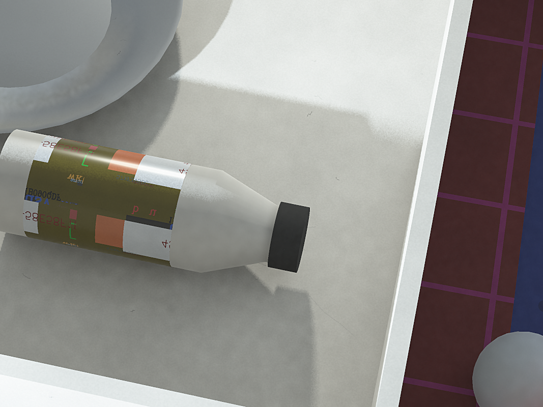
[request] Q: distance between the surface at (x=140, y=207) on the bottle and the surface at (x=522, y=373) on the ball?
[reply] 0.178 meters
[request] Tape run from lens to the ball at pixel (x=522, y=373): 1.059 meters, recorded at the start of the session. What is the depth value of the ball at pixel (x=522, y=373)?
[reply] 1.059 meters
